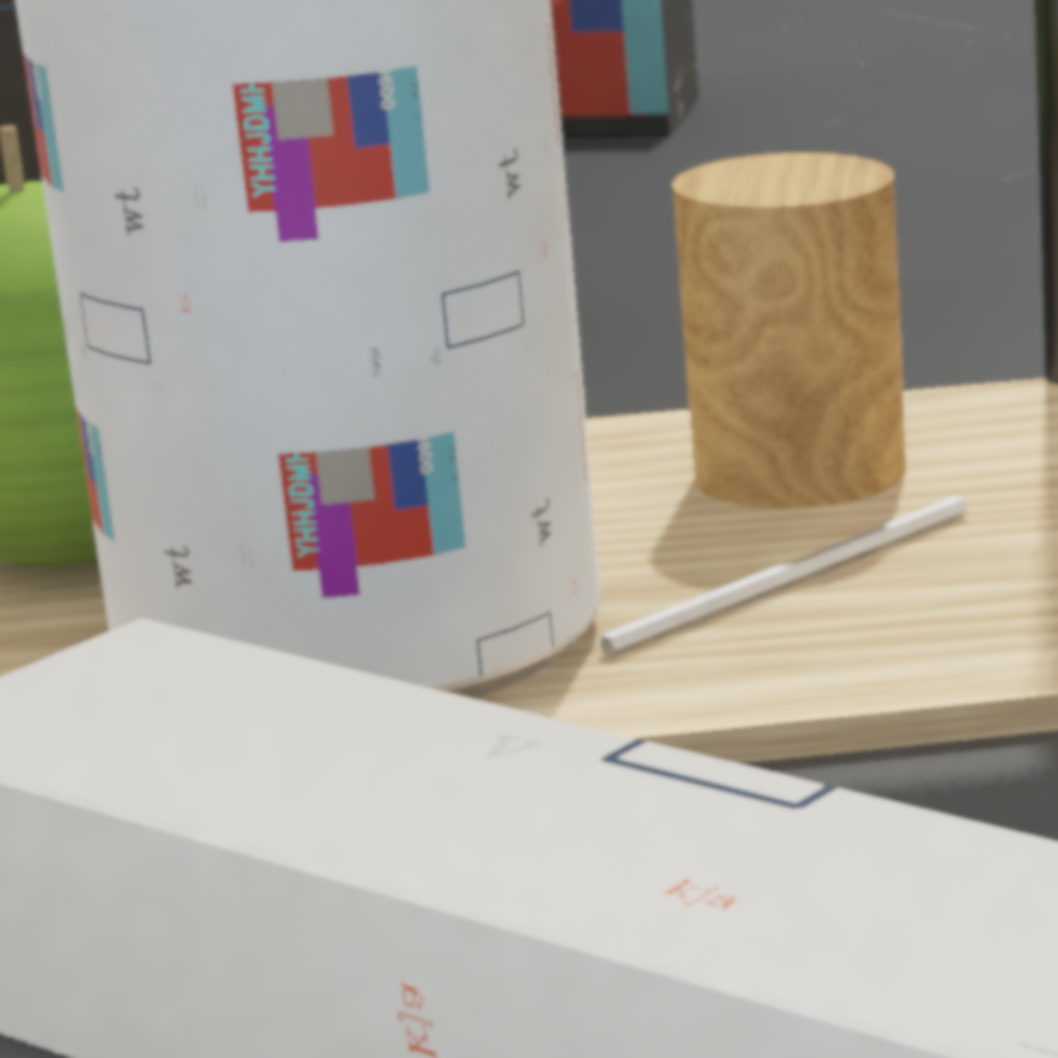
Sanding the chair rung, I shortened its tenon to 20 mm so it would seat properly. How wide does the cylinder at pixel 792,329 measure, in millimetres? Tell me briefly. I'd say 36 mm.
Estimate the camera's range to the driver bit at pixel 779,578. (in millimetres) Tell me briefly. 548 mm.
